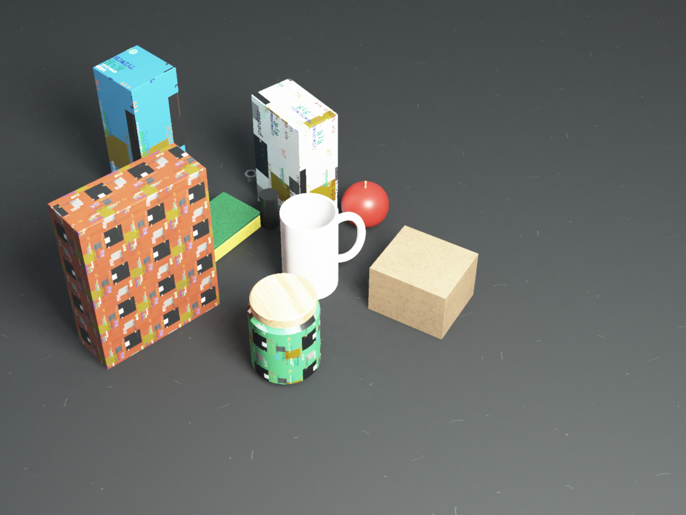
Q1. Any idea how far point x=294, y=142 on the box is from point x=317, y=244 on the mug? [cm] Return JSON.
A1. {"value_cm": 13.3}

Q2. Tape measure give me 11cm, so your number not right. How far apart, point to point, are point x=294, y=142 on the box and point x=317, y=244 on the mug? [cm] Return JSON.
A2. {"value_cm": 11}

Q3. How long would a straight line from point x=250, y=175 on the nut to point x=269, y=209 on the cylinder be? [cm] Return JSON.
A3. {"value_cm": 8.9}

